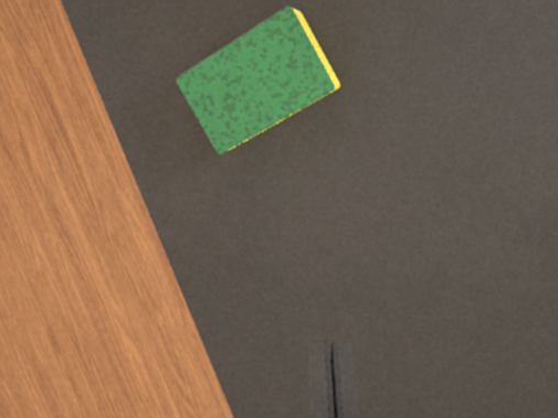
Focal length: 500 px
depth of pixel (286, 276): 380 mm
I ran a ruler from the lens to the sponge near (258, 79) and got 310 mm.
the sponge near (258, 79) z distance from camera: 310 mm
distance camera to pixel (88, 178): 1276 mm
